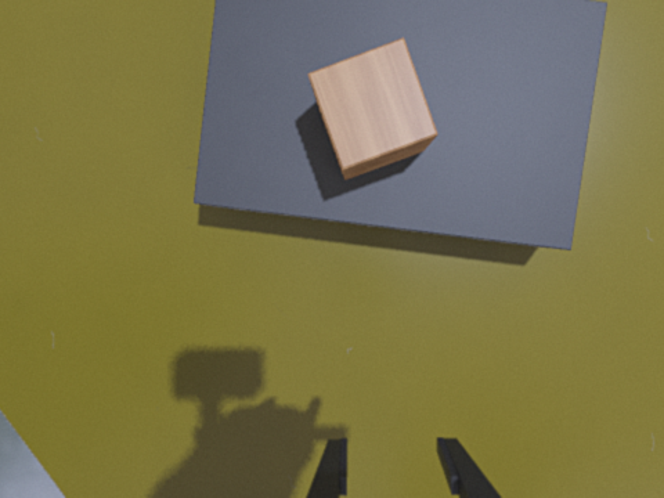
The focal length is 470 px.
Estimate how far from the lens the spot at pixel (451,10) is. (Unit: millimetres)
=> 266mm
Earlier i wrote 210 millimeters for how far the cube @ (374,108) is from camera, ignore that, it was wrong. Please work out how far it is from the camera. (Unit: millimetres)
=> 222mm
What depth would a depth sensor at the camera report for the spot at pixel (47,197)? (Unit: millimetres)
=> 334mm
